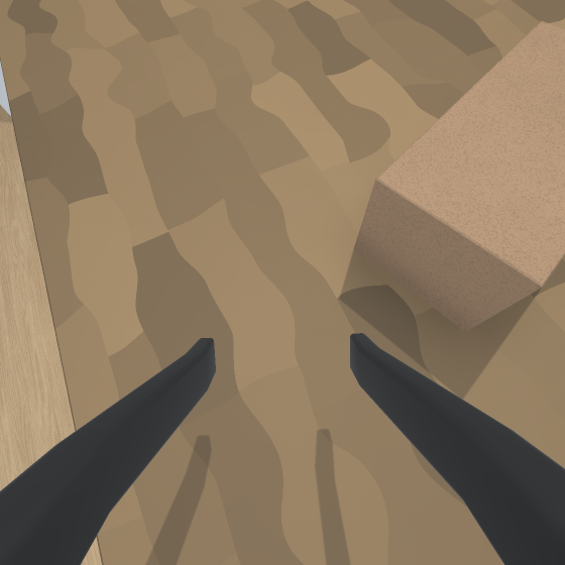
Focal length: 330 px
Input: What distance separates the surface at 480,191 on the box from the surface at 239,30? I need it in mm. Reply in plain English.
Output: Measured point to point, the surface at 480,191 on the box and the surface at 239,30 are 339 millimetres apart.
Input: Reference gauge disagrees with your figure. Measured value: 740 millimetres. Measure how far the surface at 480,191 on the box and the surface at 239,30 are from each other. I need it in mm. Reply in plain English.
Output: Going straight from the surface at 480,191 on the box to the surface at 239,30 covers 740 millimetres.
